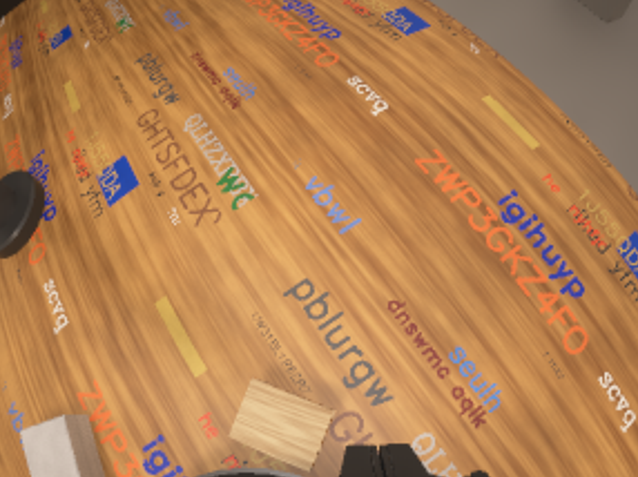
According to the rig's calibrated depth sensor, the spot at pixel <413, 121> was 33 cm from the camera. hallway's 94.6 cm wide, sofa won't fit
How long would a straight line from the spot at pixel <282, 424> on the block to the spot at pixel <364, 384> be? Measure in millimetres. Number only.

63

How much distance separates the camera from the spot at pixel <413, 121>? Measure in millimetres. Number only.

330

